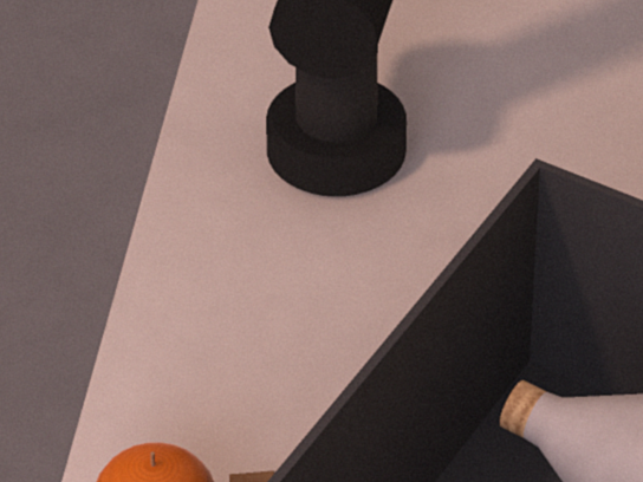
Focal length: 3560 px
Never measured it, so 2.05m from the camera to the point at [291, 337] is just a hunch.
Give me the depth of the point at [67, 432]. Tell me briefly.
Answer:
Measured from the camera, the point at [67, 432] is 3.46m away.
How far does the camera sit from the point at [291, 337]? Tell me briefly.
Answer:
The camera sees the point at [291, 337] at a depth of 2.29m.
